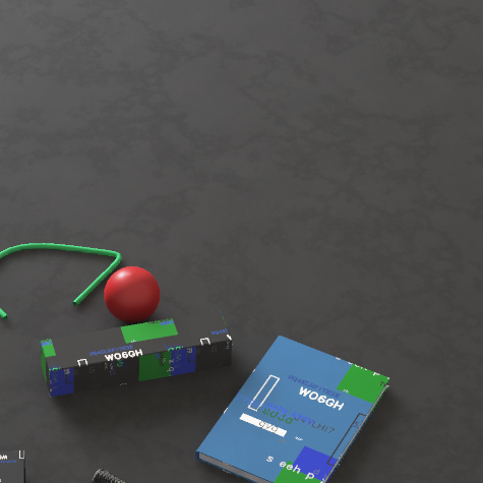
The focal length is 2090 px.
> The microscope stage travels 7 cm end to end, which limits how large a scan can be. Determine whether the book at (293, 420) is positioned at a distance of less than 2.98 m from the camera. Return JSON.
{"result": true}
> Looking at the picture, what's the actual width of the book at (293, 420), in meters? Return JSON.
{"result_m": 0.12}
